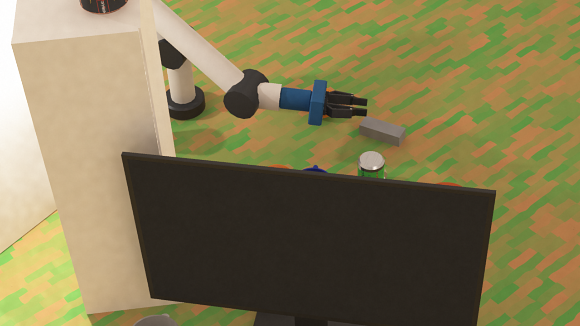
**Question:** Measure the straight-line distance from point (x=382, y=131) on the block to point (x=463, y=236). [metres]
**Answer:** about 0.68 m

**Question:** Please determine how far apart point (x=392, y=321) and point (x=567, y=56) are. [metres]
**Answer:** about 0.98 m

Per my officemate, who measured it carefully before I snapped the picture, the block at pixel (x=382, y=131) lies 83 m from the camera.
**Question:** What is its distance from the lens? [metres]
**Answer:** It looks closer to 2.22 m, so I'd double-check that 83 m.

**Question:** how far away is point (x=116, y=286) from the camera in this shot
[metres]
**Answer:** about 1.88 m

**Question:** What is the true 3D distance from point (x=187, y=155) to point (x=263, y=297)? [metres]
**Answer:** about 0.55 m

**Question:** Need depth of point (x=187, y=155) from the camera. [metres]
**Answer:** about 2.23 m

